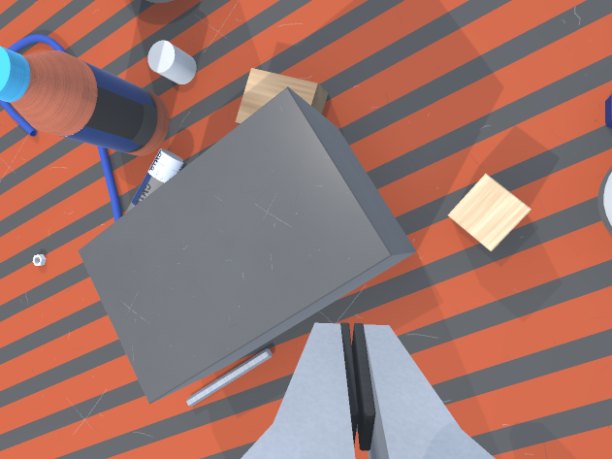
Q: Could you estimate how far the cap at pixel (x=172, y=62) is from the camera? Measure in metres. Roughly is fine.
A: 0.36
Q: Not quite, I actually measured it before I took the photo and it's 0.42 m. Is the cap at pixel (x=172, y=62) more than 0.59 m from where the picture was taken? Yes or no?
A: no
